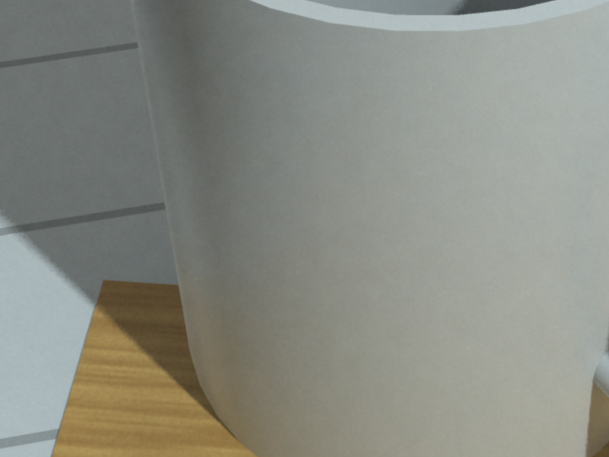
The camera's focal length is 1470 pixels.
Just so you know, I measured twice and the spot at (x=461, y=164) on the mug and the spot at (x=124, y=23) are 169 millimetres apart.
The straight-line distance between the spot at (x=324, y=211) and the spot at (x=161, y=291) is 92 millimetres.
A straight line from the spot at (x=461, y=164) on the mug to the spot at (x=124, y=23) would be 169 millimetres long.
